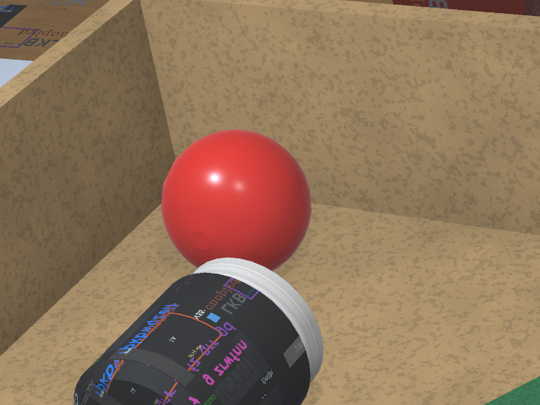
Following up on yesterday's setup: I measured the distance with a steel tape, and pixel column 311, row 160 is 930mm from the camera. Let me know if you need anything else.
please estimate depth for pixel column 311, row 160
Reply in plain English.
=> The distance between the lens and pixel column 311, row 160 is 930mm.
